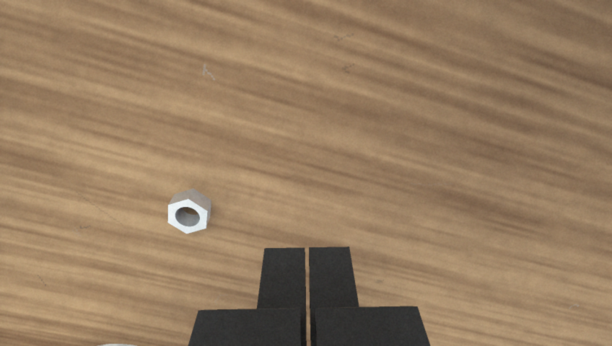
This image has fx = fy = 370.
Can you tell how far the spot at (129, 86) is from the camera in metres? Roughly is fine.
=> approx. 0.11 meters
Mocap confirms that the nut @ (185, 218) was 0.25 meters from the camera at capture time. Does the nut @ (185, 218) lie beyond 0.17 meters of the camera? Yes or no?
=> yes
